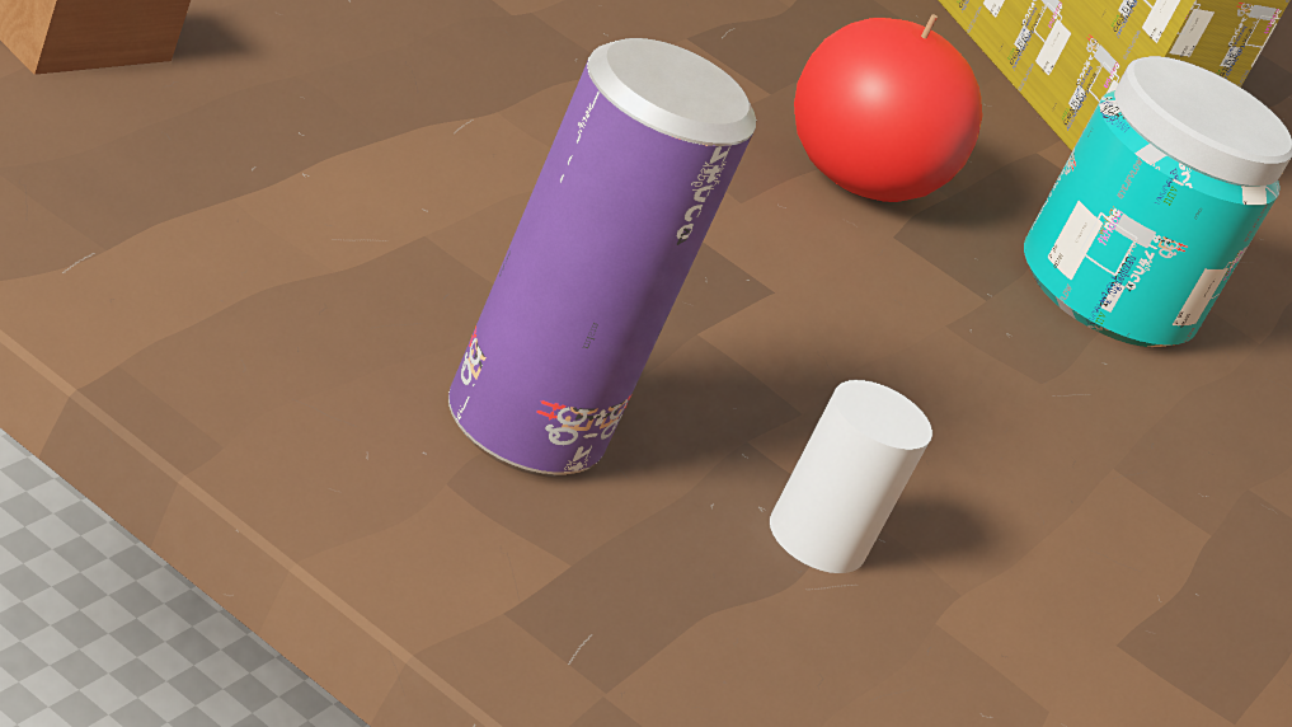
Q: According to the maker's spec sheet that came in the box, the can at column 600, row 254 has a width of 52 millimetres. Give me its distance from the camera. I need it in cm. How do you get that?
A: Physical size ≈ 5.2 cm (your figure)
Endpoints: (519, 223), (677, 293)
Size in the image = √((677 - 519)² + (293 - 223)²) = 173 px
Focal length ≈ 2440 px
Distance from the camera = focal length × physical size / size in the image = 2440 × 5.2 / 173 = 73.3 cm
